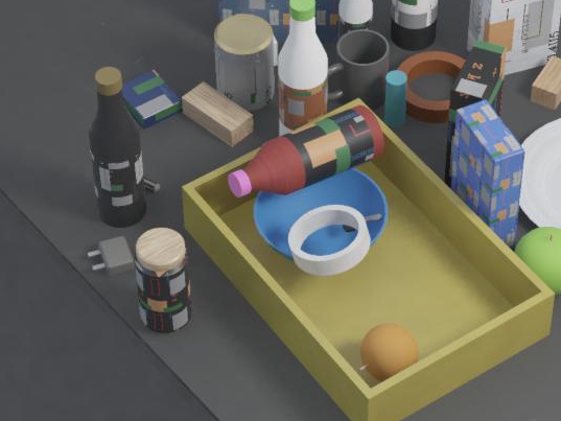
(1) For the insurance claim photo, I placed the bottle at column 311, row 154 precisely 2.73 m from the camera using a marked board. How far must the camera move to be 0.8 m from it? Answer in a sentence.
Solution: That comes to 1.93 m.
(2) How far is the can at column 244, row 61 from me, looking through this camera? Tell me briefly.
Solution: 2.89 m.
